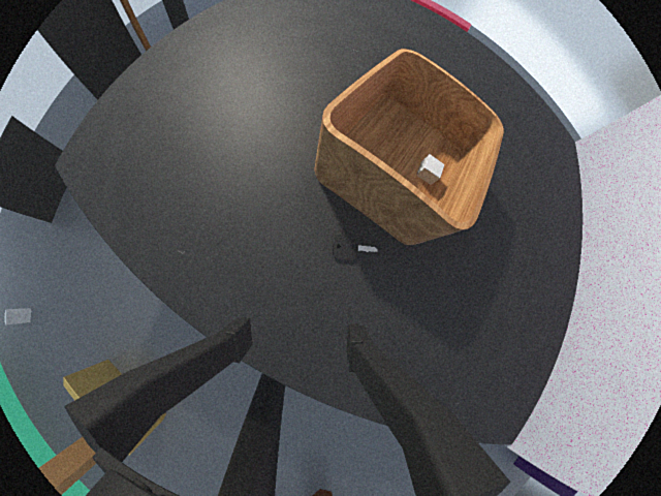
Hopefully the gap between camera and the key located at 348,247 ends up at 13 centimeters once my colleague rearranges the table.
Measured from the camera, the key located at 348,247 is 22.3 centimeters away.
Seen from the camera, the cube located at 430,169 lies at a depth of 22.4 centimeters.
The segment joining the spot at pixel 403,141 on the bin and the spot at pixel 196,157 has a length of 24.7 centimeters.
